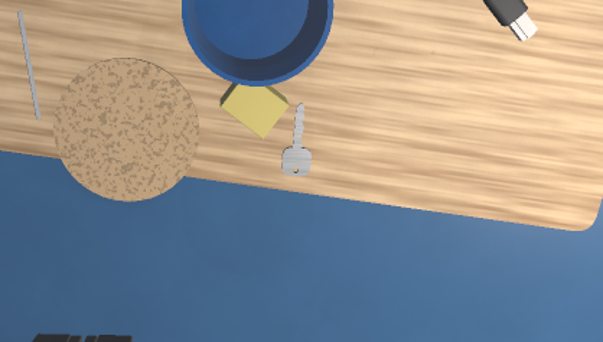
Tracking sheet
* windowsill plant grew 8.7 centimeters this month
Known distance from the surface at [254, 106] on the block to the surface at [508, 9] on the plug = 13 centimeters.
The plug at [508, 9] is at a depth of 37.5 centimeters.
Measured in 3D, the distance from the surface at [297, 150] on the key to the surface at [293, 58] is 7 centimeters.
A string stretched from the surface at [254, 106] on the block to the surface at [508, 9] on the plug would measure 13 centimeters.
